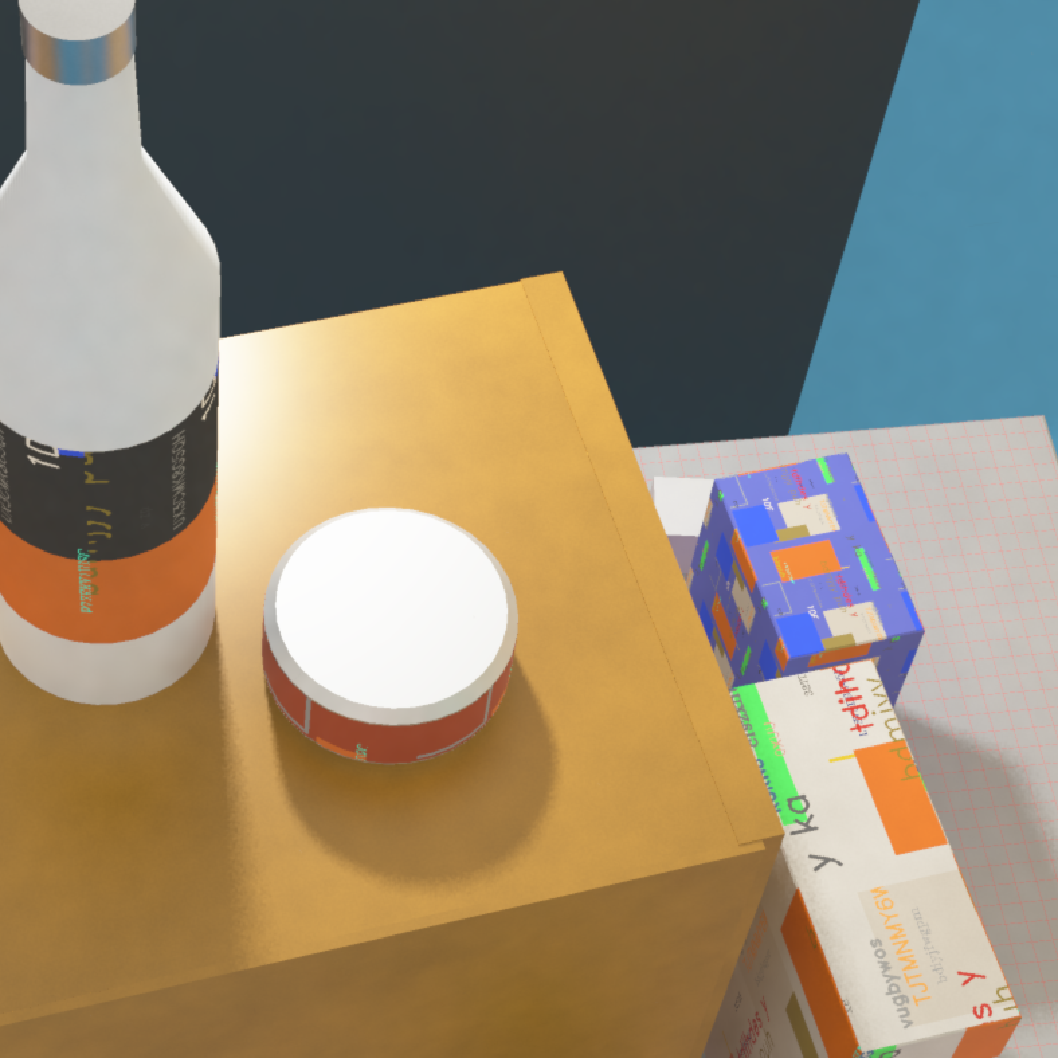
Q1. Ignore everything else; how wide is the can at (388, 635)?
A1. around 8.3 centimeters

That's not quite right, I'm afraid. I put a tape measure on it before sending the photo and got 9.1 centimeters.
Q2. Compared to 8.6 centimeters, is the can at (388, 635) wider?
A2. yes

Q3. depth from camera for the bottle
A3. around 90.2 centimeters

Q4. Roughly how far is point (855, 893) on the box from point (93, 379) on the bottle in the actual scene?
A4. around 46.2 centimeters

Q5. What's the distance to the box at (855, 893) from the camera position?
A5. around 119.9 centimeters

